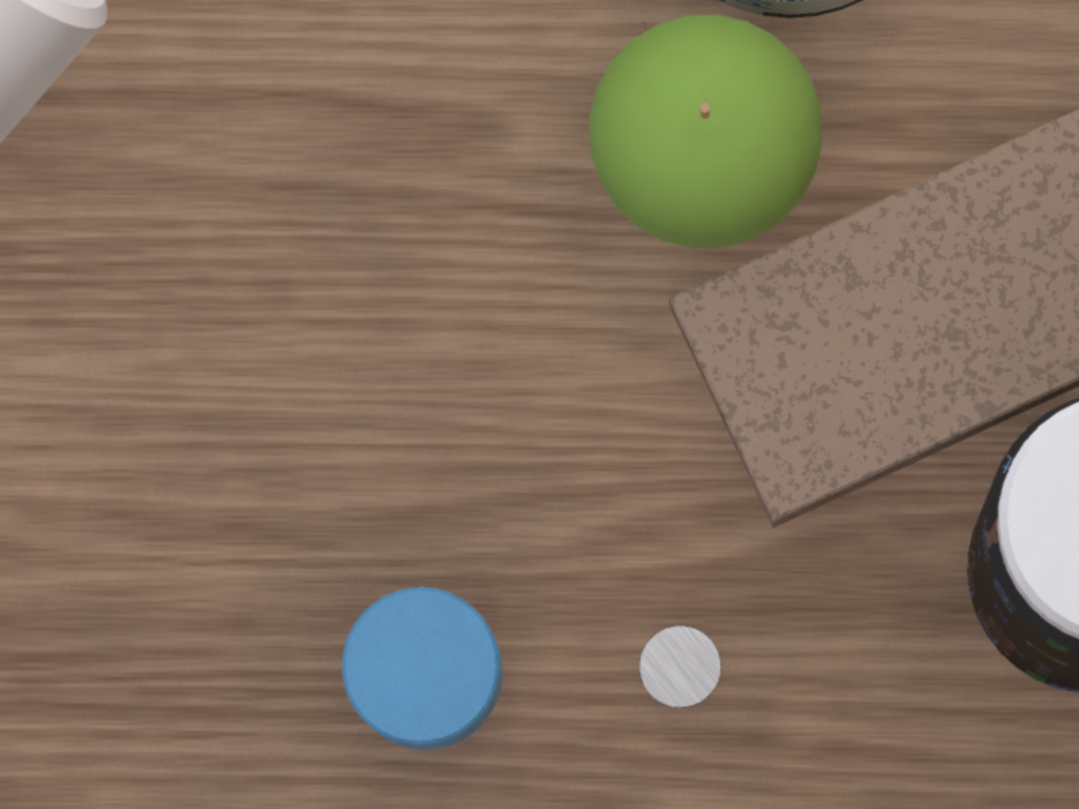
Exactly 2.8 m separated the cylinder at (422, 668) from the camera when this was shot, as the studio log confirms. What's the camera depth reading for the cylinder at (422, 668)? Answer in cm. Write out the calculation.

Depth = 280.0 cm, as given
There's nothing to calculate: the depth is 280.0 cm.
